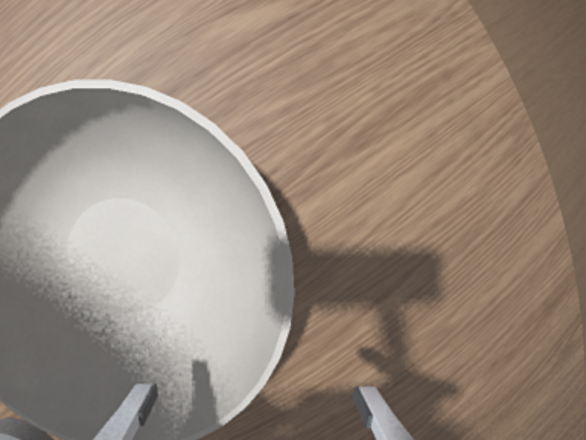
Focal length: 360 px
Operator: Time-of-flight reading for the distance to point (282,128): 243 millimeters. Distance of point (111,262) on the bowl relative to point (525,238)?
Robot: 366 millimeters
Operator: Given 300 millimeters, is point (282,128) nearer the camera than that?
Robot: yes
